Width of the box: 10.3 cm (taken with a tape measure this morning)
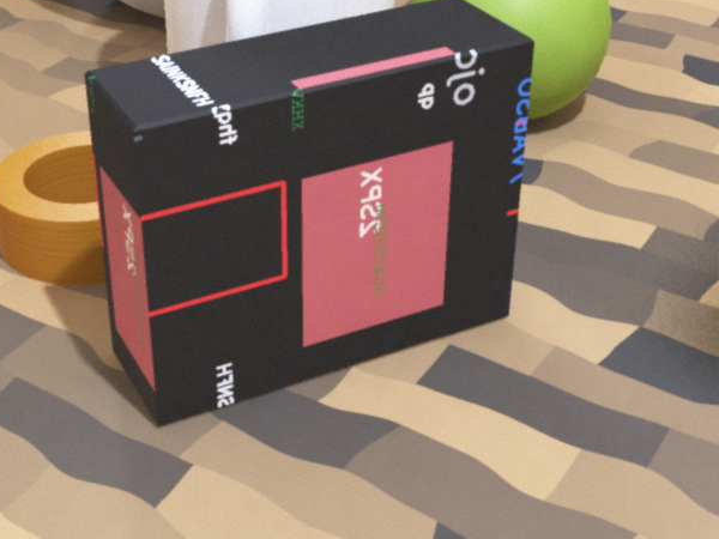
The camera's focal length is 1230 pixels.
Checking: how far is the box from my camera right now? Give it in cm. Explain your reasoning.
Actual size: about 10.3 cm (your figure)
Edge pixels: (104, 252), (523, 166)
Apparent size = sqrt((523 - 104)^2 + (252 - 166)^2) = 428 px
Depth = focal length * actual size / apparent size = 1230 * 10.3 / 428 = 29.6 cm
